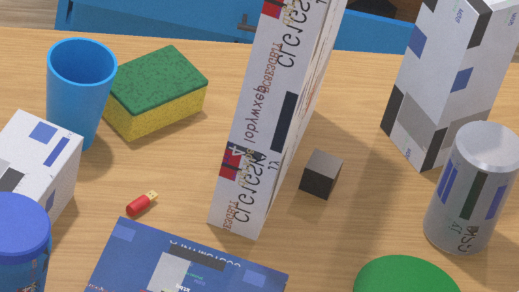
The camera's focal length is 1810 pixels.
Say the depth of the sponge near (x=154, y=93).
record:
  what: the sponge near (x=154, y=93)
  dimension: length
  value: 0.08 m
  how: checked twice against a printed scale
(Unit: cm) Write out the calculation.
Real size = 8.0 cm (your figure)
Edges: (102, 113), (198, 71)
Size in pixels = √((198 − 102)² + (113 − 71)²) = 105 px
Distance = focal length × real size ÷ size in pixels = 1810 × 8.0 ÷ 105 = 137.9 cm
